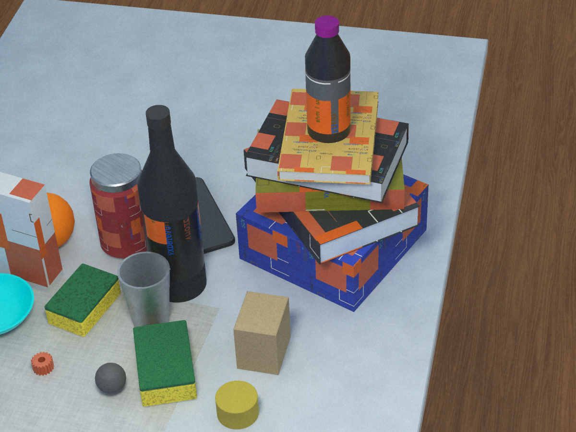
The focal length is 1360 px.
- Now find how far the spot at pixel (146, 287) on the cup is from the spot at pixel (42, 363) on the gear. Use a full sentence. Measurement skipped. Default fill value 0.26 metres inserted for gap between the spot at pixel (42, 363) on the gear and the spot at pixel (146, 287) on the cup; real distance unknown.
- The vector from the spot at pixel (42, 363) on the gear to the spot at pixel (146, 287) on the cup has a length of 0.17 metres.
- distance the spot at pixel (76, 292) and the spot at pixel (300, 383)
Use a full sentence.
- The spot at pixel (76, 292) and the spot at pixel (300, 383) are 0.33 metres apart.
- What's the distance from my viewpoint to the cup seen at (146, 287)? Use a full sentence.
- Relative to the camera, the cup seen at (146, 287) sits at a depth of 1.74 metres.
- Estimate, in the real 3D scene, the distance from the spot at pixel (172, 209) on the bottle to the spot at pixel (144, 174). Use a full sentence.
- A straight line from the spot at pixel (172, 209) on the bottle to the spot at pixel (144, 174) would be 0.06 metres long.
